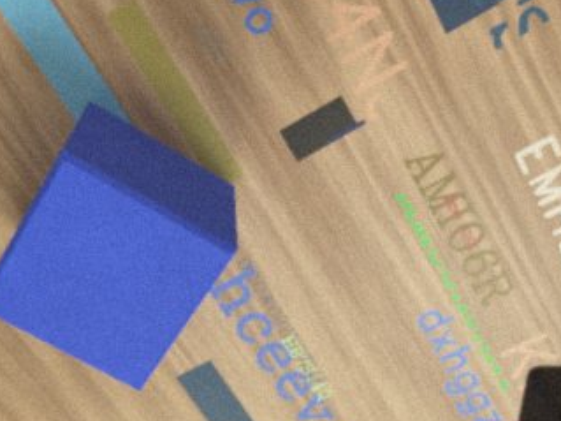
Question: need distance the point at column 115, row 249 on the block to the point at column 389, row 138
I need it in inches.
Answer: 2.8

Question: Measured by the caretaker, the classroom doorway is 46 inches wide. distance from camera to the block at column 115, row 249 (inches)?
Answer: 6.3

